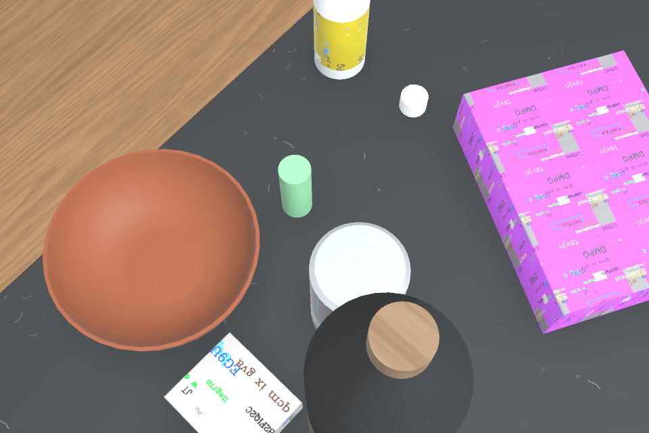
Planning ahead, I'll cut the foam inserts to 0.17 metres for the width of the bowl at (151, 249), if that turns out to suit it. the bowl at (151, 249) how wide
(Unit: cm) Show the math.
Distance from the camera ≈ 61.0 cm
Opposite edges: (45, 238), (257, 261)
Span in pixels = sqrt((257 - 45)^2 + (261 - 238)^2) = 213 px
Focal length ≈ 750 px
True span = distance from the camera * span in pixels / focal length = 61.0 * 213 / 750 = 17.3 cm
